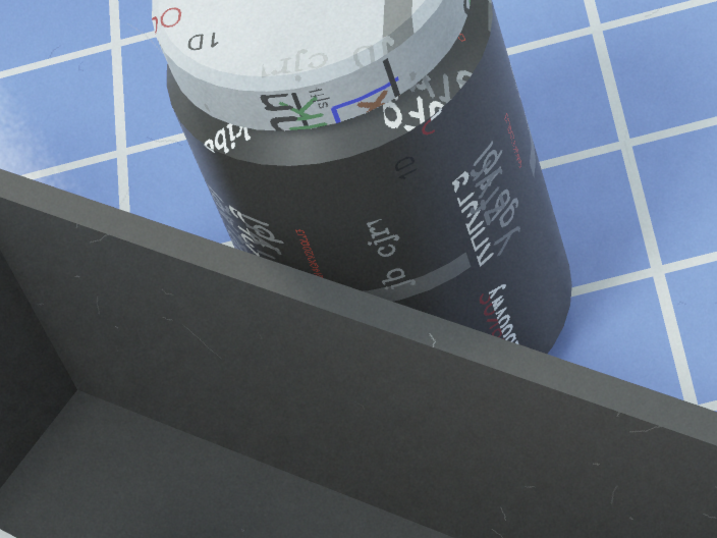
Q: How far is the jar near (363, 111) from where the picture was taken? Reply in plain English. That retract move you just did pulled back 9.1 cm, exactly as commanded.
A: It's roughly 47 cm from the lens.
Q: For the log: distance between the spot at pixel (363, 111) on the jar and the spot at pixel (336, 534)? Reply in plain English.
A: It's about 10.4 cm.
